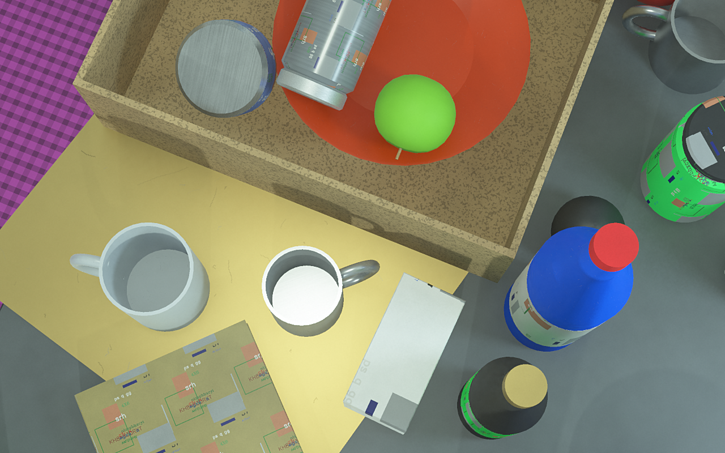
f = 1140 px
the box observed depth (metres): 0.963
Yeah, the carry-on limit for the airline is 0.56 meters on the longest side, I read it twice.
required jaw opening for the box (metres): 0.058
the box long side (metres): 0.124
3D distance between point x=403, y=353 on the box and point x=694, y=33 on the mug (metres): 0.433
